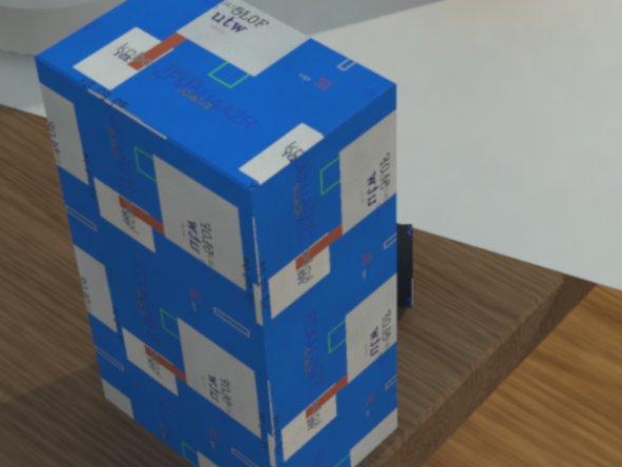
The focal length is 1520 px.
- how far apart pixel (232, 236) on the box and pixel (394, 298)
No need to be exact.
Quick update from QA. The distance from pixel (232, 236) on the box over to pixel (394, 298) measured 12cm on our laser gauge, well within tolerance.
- Based on your figure, 12cm.
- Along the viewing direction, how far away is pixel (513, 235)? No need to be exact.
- 83cm.
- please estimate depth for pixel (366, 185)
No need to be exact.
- 60cm from the camera.
